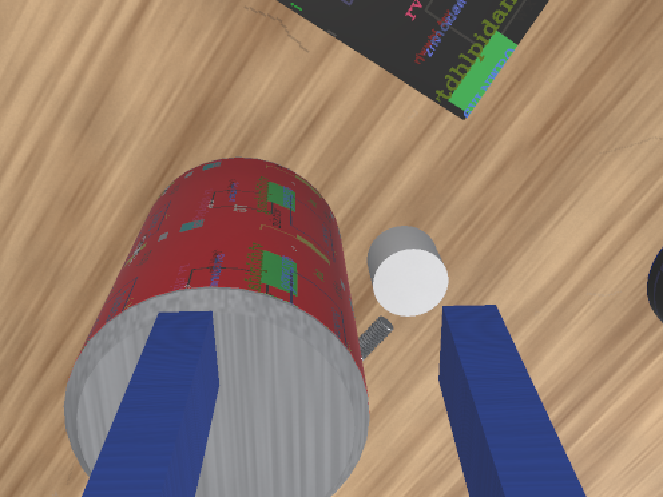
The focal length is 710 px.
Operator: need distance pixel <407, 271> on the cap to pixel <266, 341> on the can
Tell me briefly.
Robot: Somewhere around 10.3 centimeters.
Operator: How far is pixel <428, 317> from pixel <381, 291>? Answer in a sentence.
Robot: It's about 3.9 centimeters.
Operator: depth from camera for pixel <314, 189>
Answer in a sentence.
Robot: Its depth is about 25.5 centimeters.
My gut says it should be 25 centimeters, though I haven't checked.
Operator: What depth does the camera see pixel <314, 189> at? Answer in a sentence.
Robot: The depth is 25.5 centimeters.
